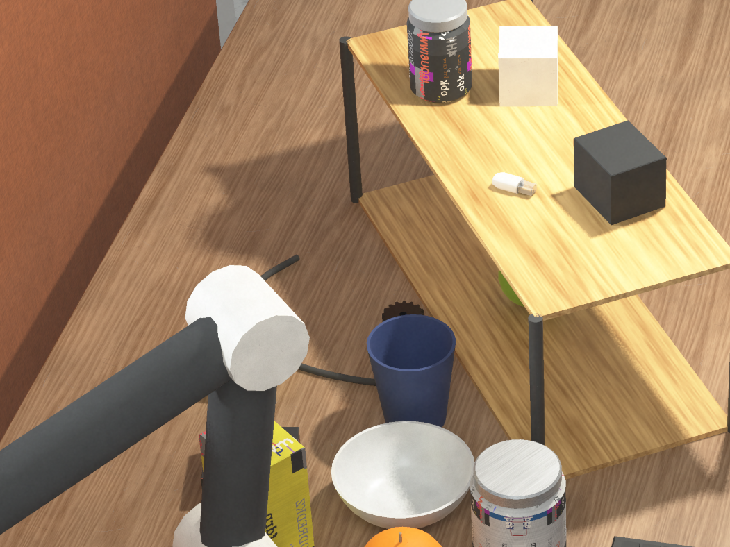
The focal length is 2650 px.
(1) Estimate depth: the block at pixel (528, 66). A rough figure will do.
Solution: ~2.6 meters.
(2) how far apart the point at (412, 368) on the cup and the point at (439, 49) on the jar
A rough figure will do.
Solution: ~0.3 meters.
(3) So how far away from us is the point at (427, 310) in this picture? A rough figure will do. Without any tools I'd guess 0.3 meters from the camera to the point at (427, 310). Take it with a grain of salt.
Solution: ~2.7 meters.
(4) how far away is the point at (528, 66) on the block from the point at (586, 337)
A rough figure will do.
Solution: ~0.3 meters.
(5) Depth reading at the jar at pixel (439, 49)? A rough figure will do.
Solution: ~2.6 meters.
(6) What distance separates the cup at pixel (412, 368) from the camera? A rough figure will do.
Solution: ~2.6 meters.
